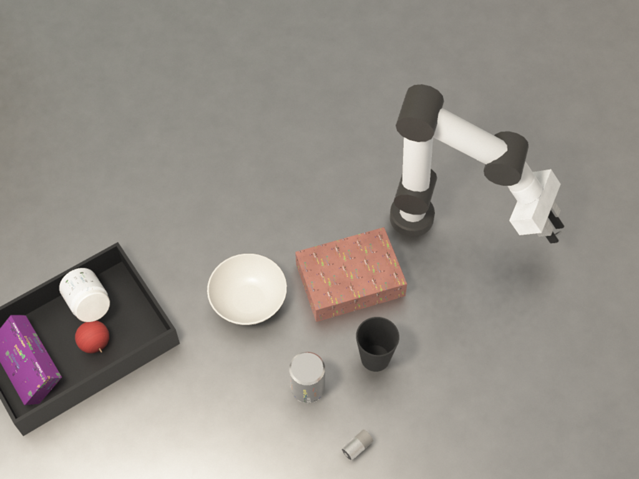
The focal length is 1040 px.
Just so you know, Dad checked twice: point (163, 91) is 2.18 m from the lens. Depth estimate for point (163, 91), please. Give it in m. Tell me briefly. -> Based on your figure, 2.18 m.
